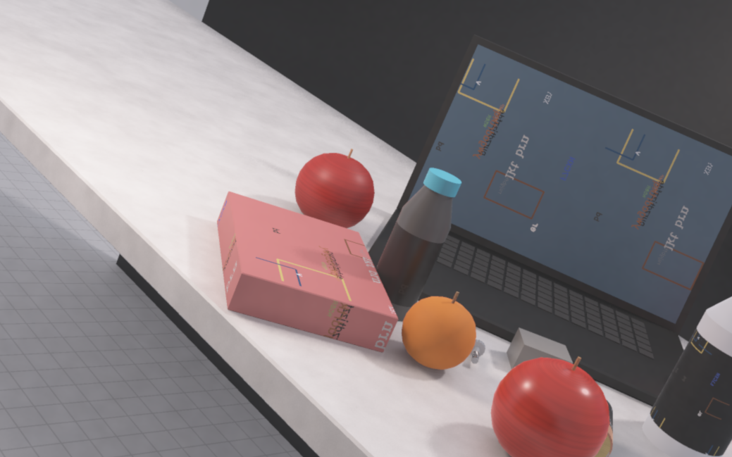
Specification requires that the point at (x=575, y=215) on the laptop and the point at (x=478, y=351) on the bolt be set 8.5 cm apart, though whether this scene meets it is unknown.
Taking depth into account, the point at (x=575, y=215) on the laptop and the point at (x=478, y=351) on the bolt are 34.6 cm apart.
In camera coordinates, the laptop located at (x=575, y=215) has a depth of 114.5 cm.
